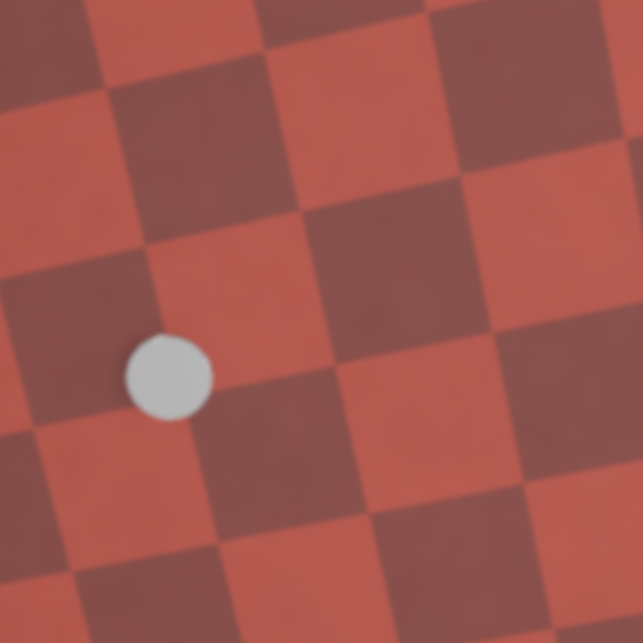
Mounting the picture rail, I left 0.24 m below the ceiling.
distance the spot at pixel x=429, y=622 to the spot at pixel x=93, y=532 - 0.09 m
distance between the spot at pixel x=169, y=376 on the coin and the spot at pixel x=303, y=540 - 0.06 m
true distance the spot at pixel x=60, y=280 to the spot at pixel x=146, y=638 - 0.1 m
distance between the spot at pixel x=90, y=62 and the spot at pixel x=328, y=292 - 0.08 m
